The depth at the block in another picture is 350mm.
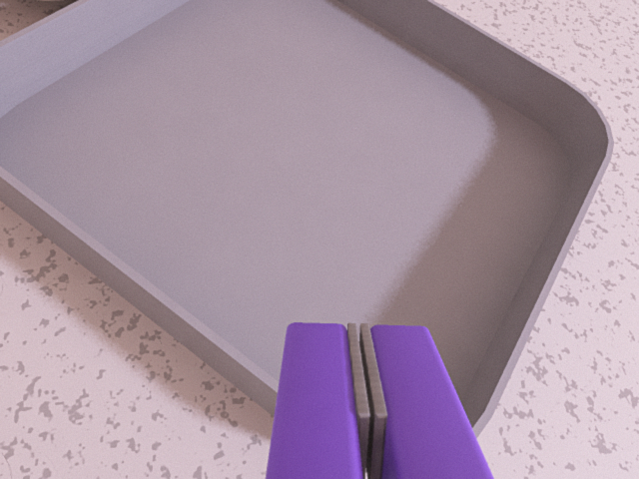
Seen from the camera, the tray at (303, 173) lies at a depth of 241mm.
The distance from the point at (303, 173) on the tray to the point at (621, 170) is 192mm.
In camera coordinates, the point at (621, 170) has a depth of 289mm.
